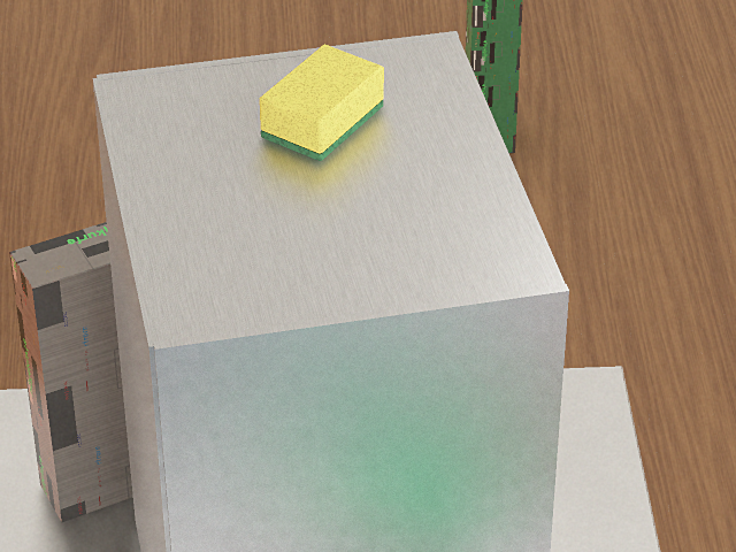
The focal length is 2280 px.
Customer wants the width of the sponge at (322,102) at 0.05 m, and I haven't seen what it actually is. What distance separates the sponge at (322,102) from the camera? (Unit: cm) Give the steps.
Physical size ≈ 6.5 cm
Endpoints: (293, 69), (350, 133)
Apparent size = √((350 - 293)² + (133 - 69)²) = 86 px
Depth = focal length · physical size / apparent size = 2280 · 6.5 / 86 = 172.3 cm
